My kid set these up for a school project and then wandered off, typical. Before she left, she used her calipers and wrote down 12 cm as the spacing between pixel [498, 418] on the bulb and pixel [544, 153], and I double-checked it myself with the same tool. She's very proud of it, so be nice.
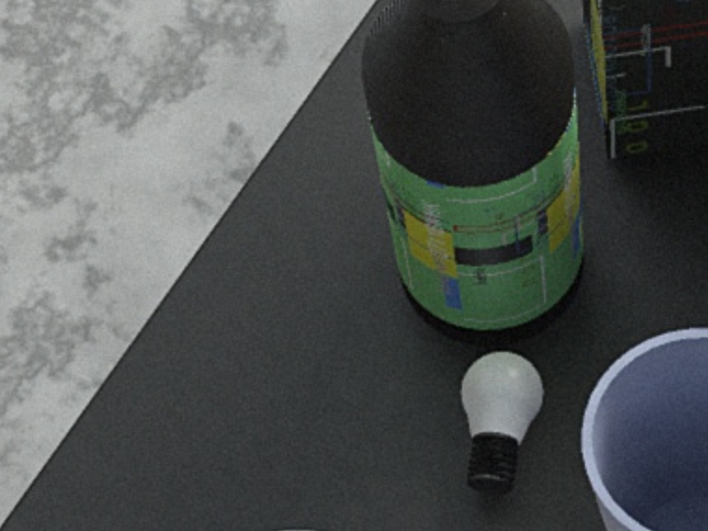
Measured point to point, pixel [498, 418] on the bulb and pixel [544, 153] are 12 cm apart.
